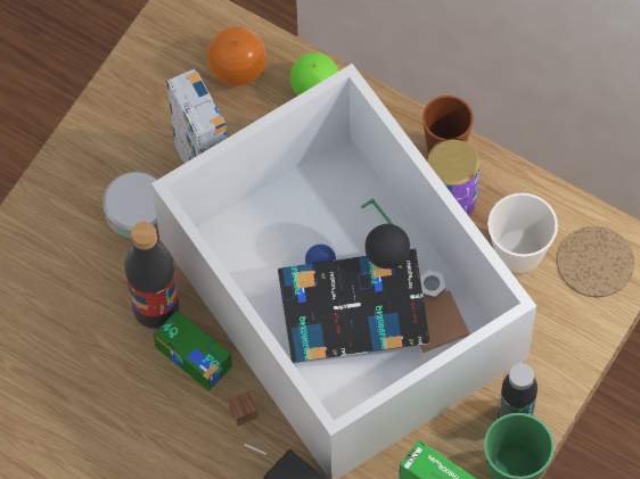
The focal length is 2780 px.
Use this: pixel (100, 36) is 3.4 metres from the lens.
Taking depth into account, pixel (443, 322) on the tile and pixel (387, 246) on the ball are 0.11 metres apart.
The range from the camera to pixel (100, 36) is 3.4 metres.
